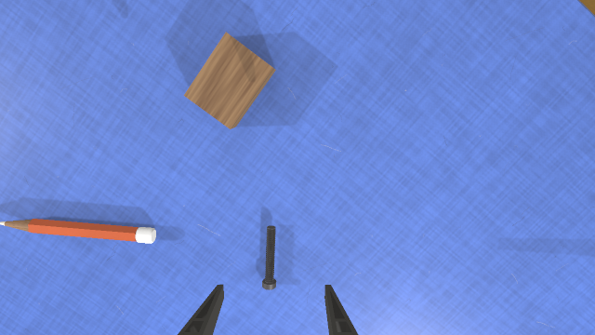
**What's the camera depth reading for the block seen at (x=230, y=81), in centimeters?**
21 cm

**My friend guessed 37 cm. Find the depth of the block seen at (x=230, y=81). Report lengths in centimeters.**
21 cm

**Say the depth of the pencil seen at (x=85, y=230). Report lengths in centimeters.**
24 cm

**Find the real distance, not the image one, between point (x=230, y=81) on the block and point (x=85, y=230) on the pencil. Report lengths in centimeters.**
14 cm

